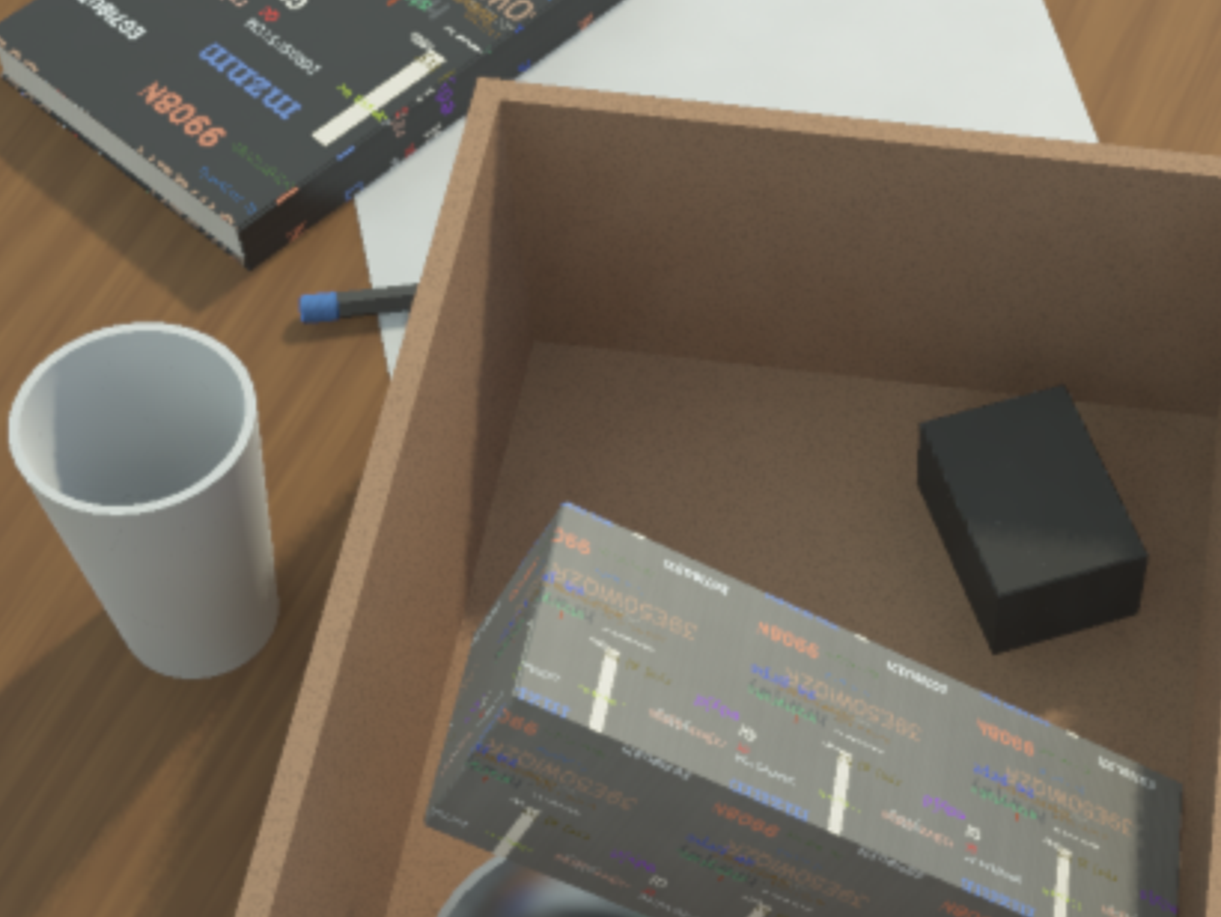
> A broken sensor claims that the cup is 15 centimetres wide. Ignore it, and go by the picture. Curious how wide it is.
6.7 centimetres.
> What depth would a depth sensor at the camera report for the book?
102.3 centimetres.
